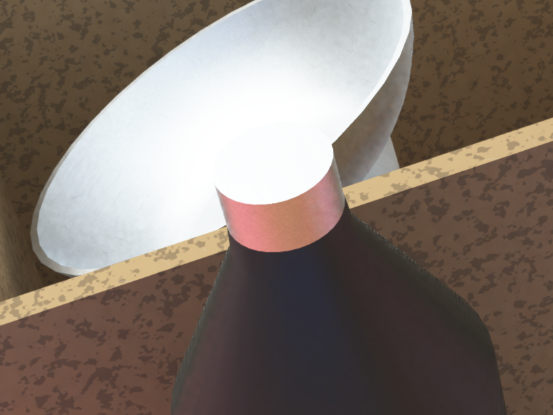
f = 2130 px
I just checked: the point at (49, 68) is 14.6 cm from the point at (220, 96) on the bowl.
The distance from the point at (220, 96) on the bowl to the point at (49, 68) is 14.6 cm.
